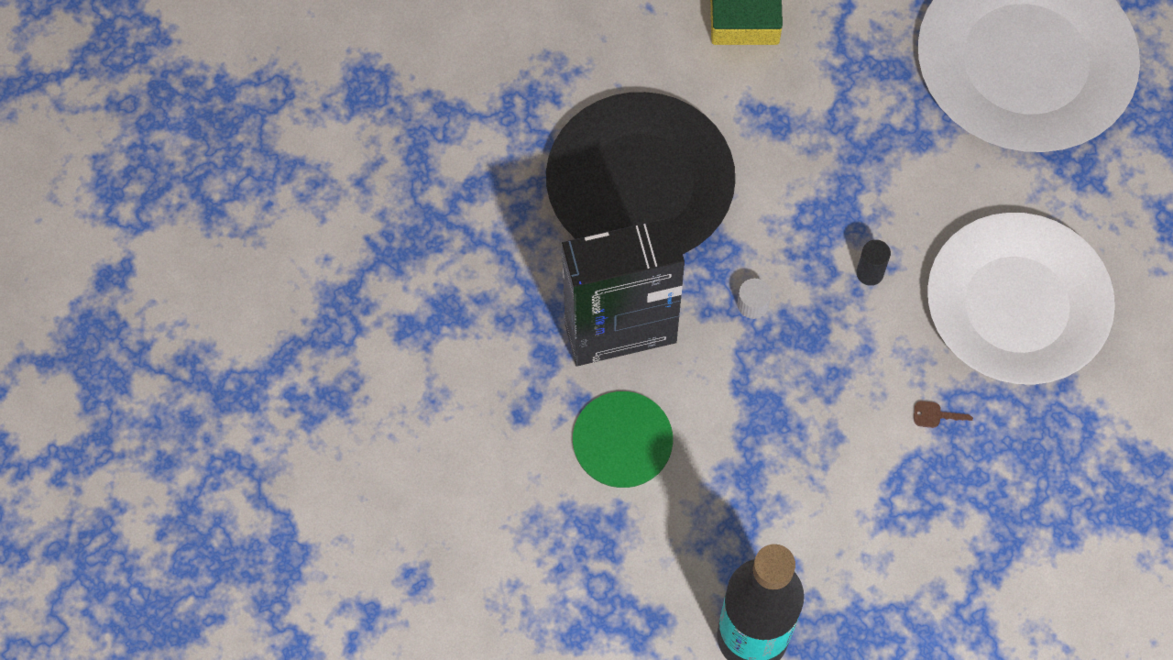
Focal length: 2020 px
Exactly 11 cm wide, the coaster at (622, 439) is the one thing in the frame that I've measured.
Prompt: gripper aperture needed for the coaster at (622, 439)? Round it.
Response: 11 cm

